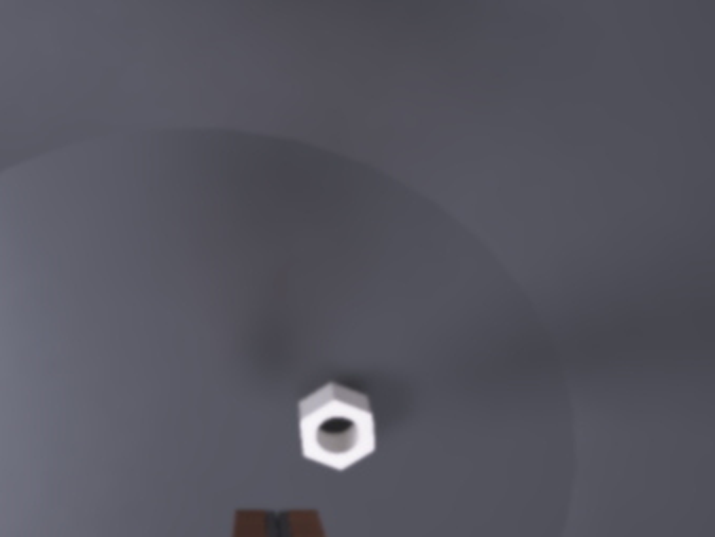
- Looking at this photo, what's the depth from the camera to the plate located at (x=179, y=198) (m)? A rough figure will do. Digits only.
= 0.13
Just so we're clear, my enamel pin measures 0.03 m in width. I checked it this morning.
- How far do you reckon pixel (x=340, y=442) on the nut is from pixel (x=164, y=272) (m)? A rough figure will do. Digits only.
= 0.05
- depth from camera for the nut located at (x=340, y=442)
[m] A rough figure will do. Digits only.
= 0.15
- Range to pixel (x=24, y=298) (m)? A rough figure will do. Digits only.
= 0.14
